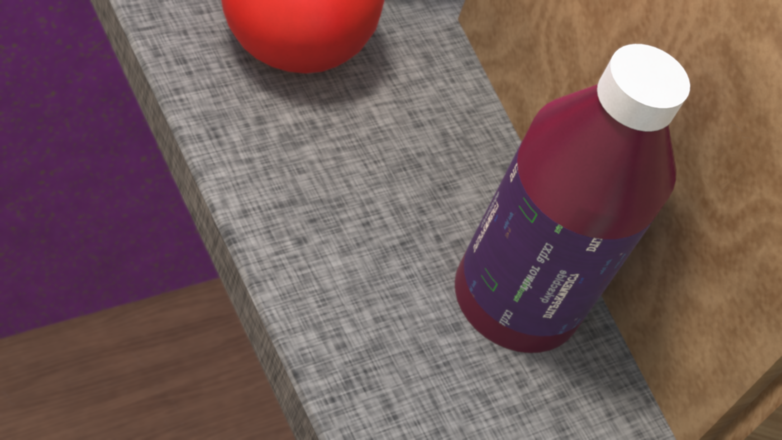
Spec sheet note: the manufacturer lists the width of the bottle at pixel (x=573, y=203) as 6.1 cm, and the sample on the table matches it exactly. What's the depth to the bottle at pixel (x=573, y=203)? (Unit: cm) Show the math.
Real size = 6.1 cm (given)
Endpoints: (515, 154), (639, 239)
Size in the image = sqrt((639 - 515)^2 + (239 - 154)^2) = 150 px
Focal length: about 1250 px
Depth = focal length * real size / size in the image = 1250 * 6.1 / 150 = 50.8 cm
